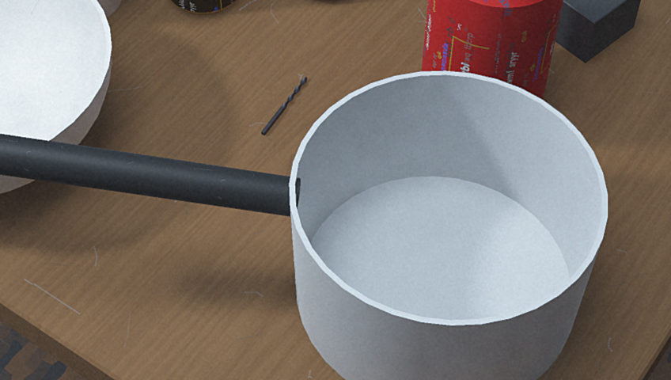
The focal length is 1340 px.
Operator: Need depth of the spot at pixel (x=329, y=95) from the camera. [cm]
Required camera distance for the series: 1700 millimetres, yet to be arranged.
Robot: 88.4 centimetres
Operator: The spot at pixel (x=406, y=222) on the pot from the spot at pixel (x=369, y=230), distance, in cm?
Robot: 2.3 centimetres
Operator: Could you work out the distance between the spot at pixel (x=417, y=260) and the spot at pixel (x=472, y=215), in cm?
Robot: 4.8 centimetres
